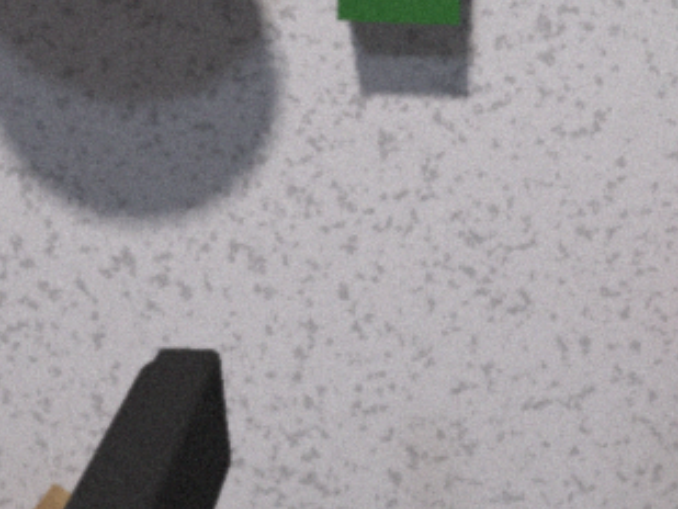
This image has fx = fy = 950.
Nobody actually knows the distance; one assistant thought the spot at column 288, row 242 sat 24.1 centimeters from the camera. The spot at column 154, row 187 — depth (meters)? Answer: Approximately 0.299 m
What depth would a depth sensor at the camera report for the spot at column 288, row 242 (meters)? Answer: Approximately 0.299 m
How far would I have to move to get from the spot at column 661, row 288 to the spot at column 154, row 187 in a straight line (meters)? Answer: Approximately 0.16 m
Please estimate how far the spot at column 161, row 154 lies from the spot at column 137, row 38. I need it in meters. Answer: Approximately 0.035 m
